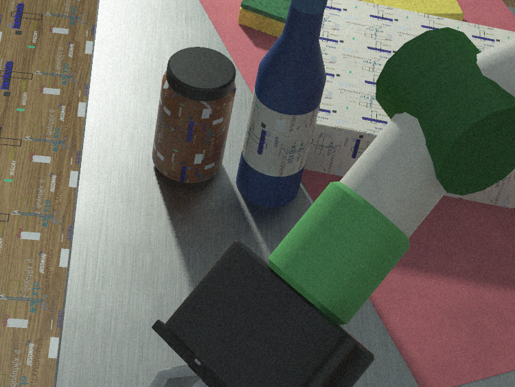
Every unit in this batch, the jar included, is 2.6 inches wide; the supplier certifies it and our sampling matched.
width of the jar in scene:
2.6 inches
